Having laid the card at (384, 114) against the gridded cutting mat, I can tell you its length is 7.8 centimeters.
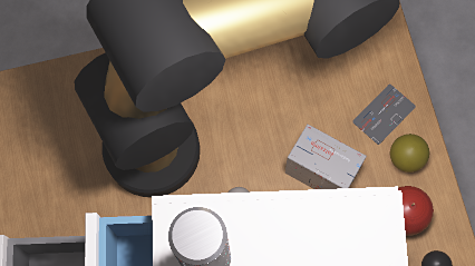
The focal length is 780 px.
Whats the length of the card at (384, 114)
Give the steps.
True size = 7.8 cm (given)
No estimate is needed, so the answer is 7.8 cm.
